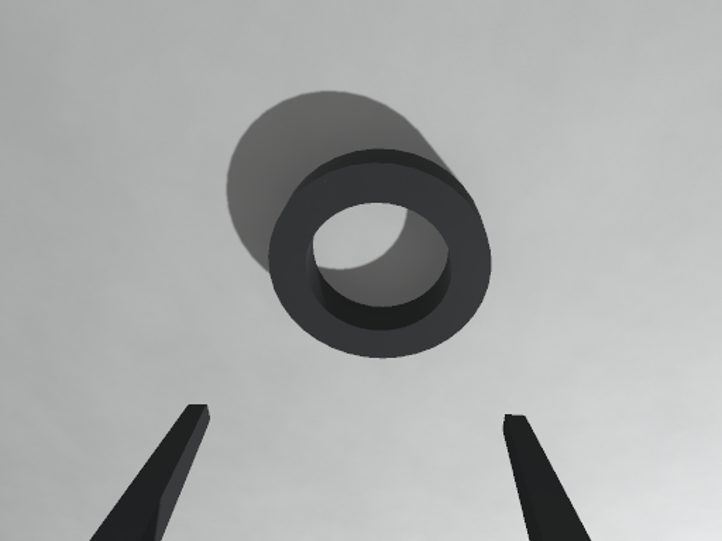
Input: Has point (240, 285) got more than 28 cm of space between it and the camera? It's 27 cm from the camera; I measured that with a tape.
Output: no
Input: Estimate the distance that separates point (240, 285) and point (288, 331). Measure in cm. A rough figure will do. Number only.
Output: 4
